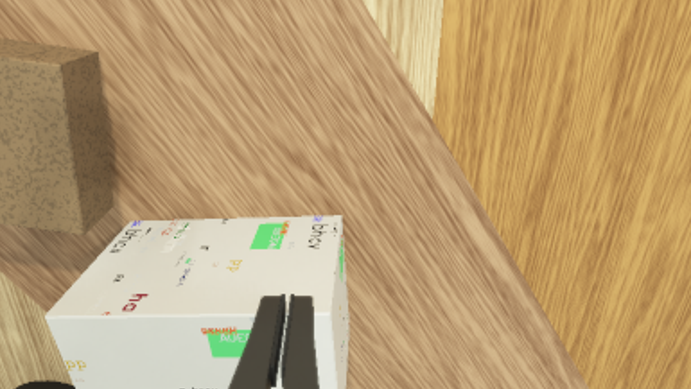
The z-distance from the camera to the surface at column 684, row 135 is 100.3 centimetres.
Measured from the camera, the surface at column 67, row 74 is 22 centimetres away.
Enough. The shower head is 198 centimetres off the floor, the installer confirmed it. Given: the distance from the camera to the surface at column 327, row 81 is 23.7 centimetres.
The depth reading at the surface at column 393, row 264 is 28.2 centimetres.
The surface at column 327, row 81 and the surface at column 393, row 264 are 11.2 centimetres apart.
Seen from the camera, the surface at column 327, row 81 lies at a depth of 23.7 centimetres.
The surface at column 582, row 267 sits 111.3 centimetres from the camera.
